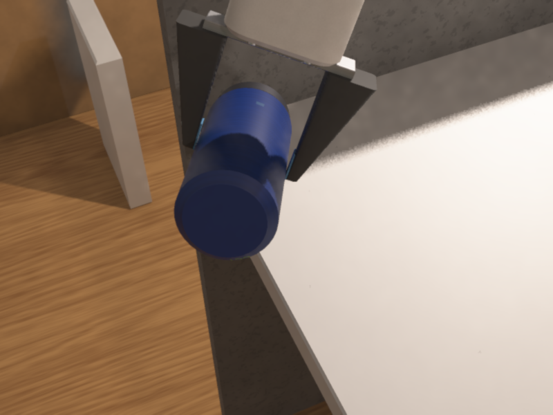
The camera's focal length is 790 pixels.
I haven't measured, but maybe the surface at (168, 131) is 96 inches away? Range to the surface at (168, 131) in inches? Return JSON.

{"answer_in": 65}

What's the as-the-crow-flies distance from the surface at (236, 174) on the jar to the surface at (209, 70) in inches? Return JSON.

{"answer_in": 3}

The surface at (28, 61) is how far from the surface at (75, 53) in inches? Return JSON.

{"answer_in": 4}

